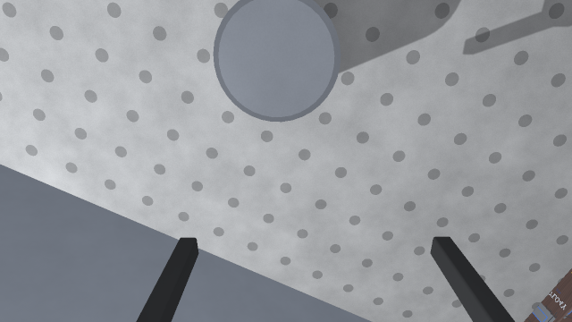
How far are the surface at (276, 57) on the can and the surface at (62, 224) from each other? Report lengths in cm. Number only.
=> 66.7
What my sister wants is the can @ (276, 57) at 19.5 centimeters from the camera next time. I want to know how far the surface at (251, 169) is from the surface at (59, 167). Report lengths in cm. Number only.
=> 20.1
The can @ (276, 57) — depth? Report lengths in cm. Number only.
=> 18.2
